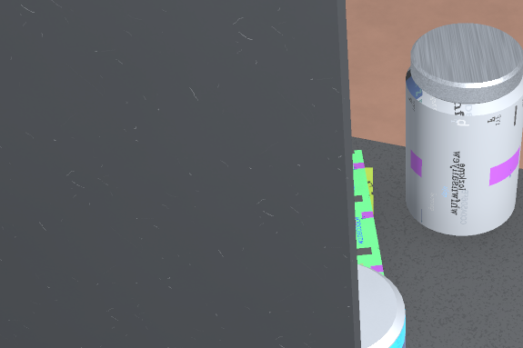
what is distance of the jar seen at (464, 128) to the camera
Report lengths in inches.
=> Approximately 26 inches.
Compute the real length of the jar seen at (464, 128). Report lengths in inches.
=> Approximately 5.4 inches.
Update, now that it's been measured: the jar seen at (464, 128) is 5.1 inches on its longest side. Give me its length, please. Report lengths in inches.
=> 5.1 inches.
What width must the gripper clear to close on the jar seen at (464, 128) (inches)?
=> Approximately 2.7 inches.
